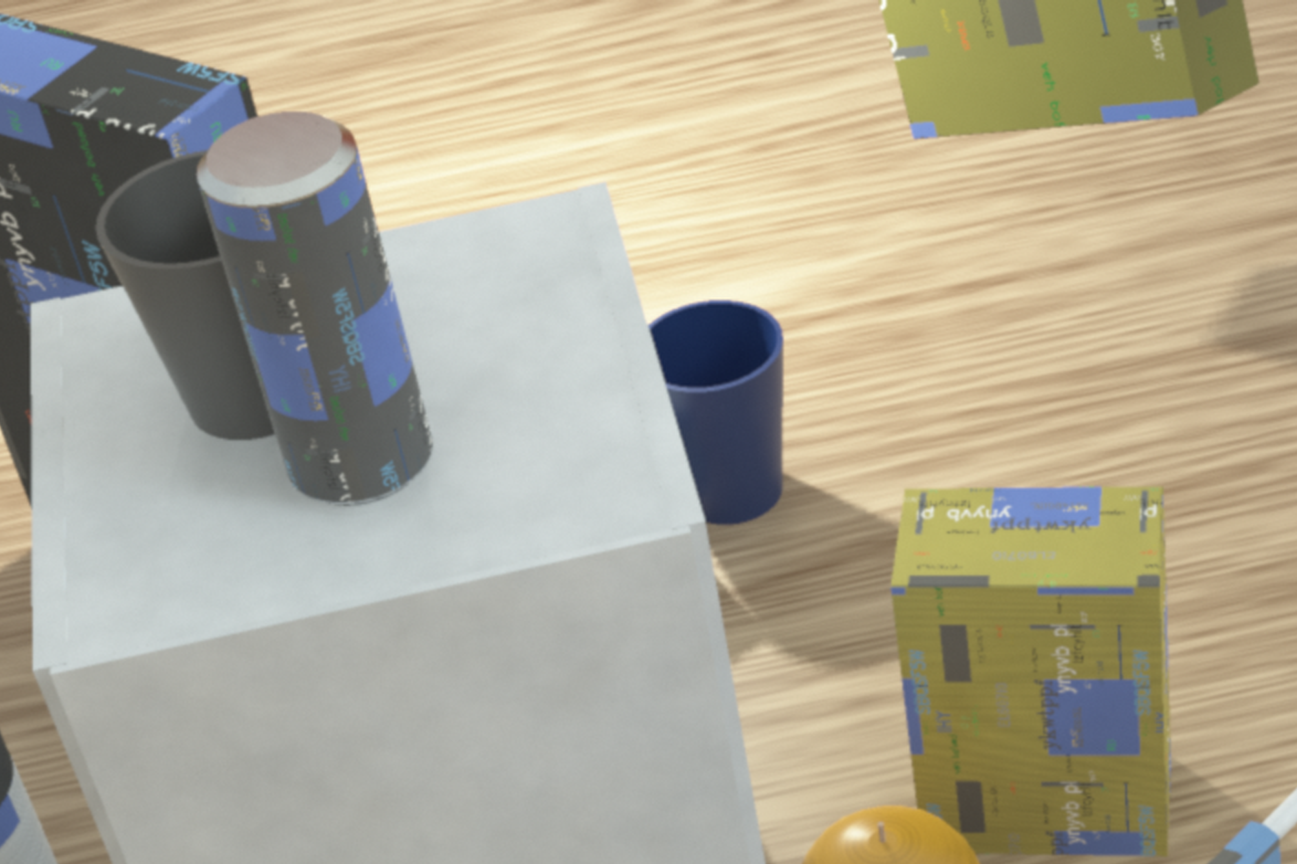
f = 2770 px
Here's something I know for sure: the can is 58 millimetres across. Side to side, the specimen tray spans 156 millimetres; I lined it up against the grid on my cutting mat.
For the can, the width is 58 millimetres.
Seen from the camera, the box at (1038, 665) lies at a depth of 1309 millimetres.
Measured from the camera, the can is 1026 millimetres away.
